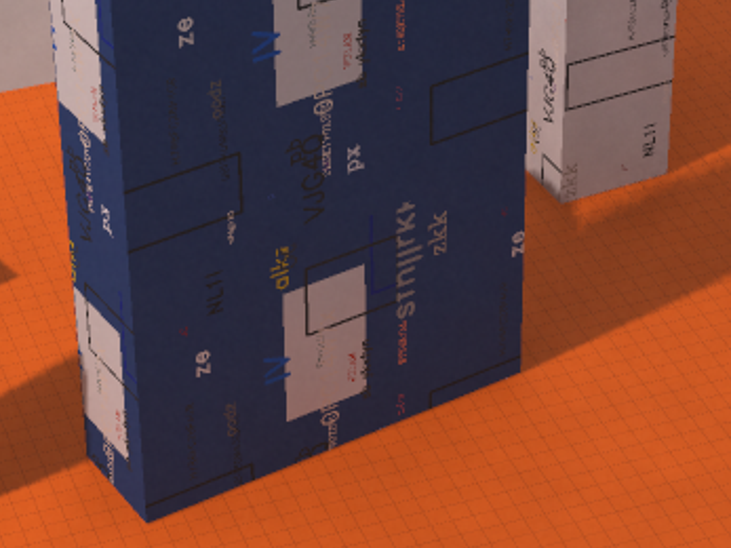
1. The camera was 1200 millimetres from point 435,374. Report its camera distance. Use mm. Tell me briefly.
1200 millimetres, as you mentioned.
